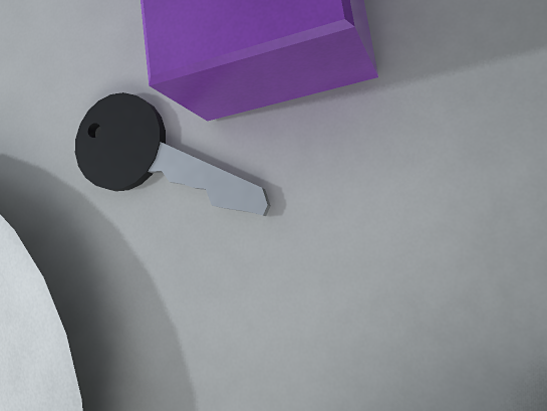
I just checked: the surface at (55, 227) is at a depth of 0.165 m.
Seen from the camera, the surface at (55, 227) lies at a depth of 0.165 m.
